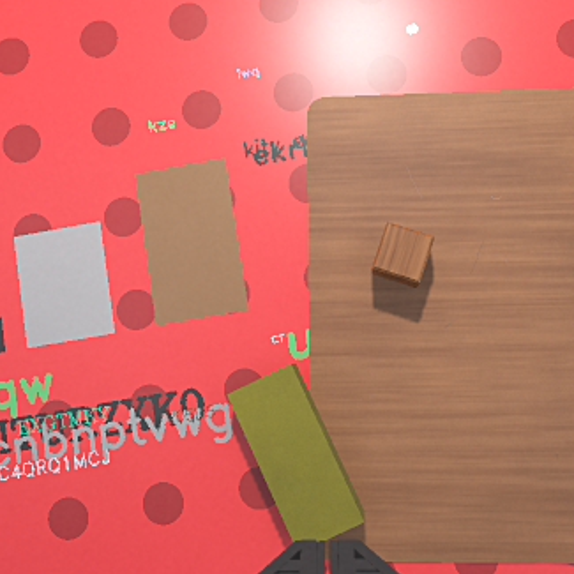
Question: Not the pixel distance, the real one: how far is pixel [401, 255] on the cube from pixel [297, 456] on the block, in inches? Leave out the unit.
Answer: 4.2

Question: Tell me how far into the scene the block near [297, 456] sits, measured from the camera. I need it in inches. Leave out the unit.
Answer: 11.6

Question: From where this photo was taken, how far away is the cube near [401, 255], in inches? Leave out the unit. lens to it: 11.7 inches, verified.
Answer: 11.7

